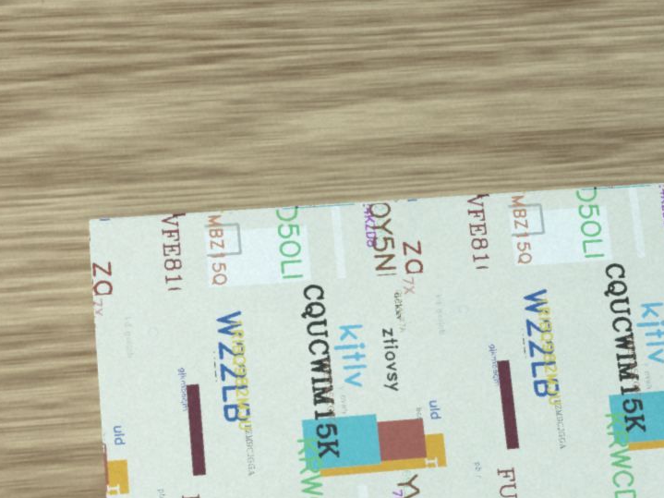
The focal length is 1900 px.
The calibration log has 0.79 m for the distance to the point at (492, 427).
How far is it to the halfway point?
That would be 0.395 m.
